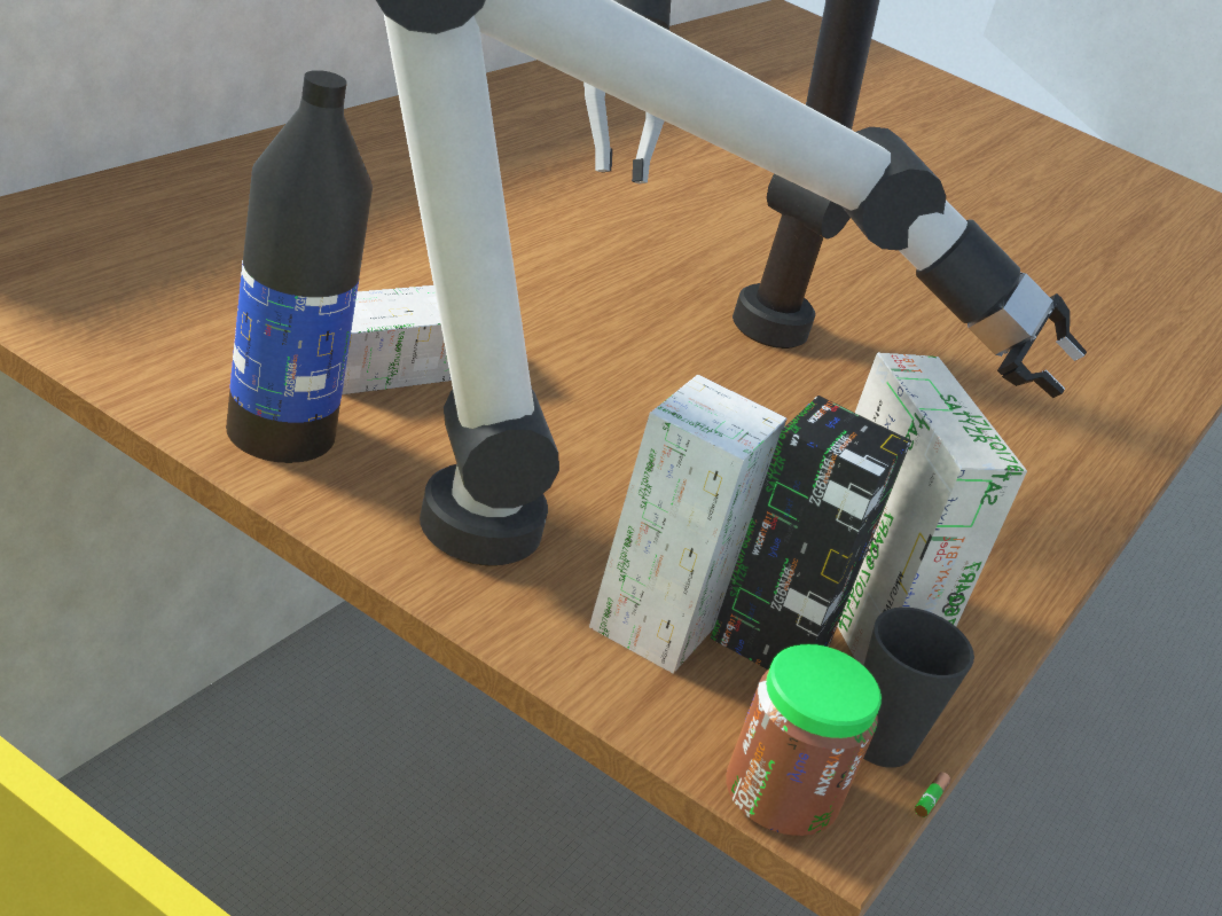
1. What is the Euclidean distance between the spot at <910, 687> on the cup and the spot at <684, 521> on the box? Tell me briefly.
Close to 0.196 metres.
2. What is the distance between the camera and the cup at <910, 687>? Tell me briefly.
1.049 metres, roughly.
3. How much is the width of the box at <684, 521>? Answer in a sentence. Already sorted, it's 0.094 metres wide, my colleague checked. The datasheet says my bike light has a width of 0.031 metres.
It's 0.094 metres.
